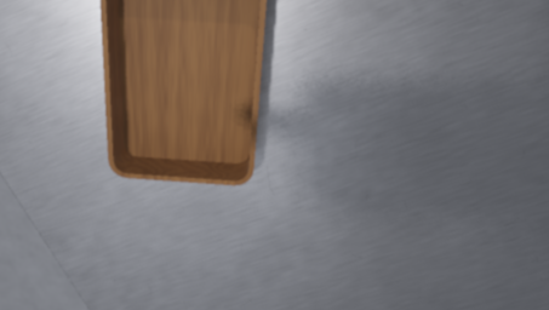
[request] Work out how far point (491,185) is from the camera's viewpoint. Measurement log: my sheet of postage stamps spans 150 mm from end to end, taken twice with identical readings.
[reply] 355 mm
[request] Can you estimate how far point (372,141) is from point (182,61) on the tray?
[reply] 132 mm
